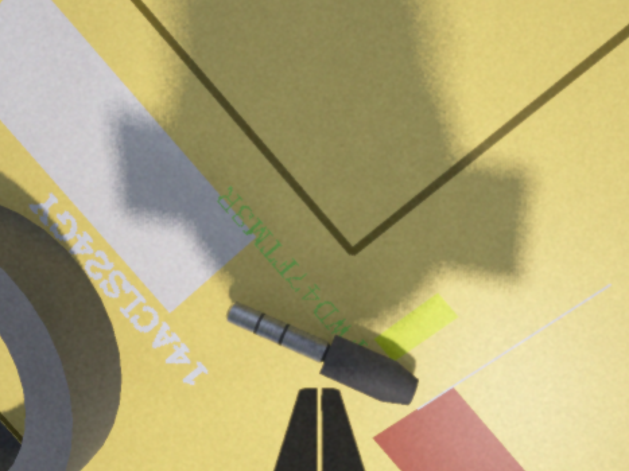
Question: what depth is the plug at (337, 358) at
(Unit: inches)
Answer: 5.4

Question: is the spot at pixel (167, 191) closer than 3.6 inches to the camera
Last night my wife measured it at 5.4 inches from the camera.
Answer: No

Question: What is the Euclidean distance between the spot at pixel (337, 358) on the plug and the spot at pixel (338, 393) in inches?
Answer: 0.6

